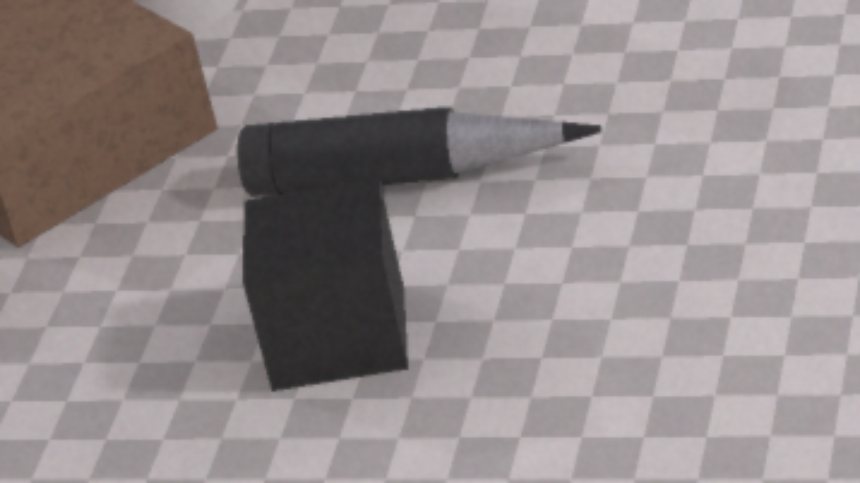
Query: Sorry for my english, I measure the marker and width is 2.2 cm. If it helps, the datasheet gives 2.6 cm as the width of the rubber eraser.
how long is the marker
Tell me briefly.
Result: 11.5 cm.
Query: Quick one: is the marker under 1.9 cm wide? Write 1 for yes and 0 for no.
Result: 0
